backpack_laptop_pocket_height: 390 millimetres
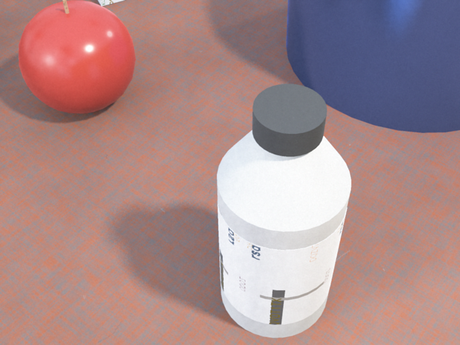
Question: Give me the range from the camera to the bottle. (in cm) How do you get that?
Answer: True span ~ 5.8 cm
Opposite edges: (217, 197), (343, 223)
Apparent span = sqrt((343 - 217)**2 + (223 - 197)**2) = 129 px
Focal length ~ 610 px
Depth = focal length * true span / apparent span = 610 * 5.8 / 129 = 27.4 cm
